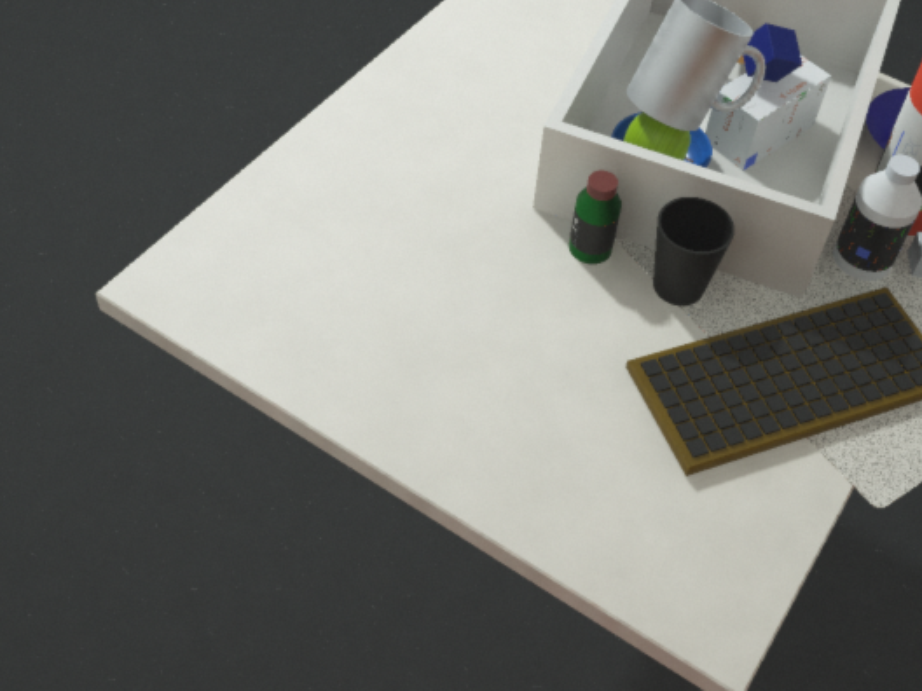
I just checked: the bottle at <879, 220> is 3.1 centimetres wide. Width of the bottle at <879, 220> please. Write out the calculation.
True size: about 3.1 cm (your figure)
Answer: 3.1 cm
